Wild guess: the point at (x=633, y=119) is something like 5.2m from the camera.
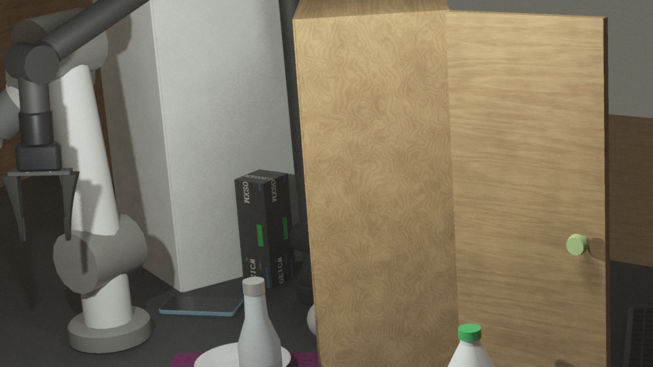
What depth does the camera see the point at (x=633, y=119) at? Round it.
About 6.5m
